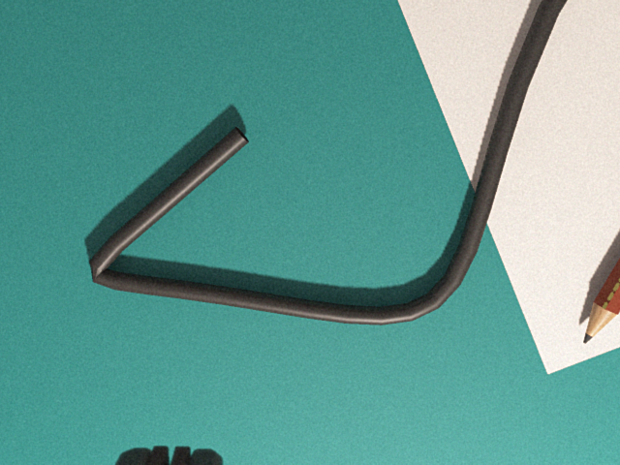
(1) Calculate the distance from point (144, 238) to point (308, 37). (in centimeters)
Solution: Looks like 7.8 cm.
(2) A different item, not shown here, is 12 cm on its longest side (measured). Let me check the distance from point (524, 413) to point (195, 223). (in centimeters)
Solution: ~12.3 cm
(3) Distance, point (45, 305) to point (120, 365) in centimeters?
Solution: About 3.1 cm, straight-line.
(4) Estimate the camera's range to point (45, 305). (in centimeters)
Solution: 20.5 cm, roughly.
